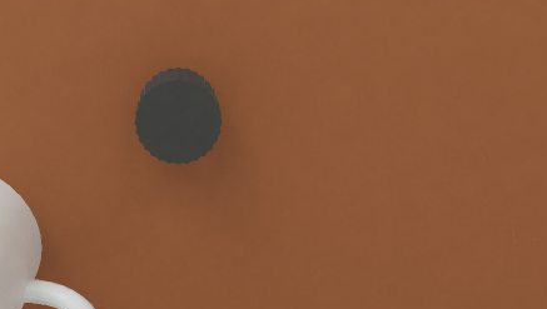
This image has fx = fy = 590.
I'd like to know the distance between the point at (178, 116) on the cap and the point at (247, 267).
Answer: 88 millimetres
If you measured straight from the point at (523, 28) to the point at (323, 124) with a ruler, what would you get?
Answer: 85 millimetres
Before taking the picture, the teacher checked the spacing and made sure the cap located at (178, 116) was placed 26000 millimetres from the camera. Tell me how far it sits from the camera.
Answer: I think there's been a mix-up: it looks like 220 millimetres, not 26000 millimetres.
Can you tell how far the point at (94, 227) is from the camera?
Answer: 254 millimetres
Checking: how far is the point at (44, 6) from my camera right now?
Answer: 222 millimetres
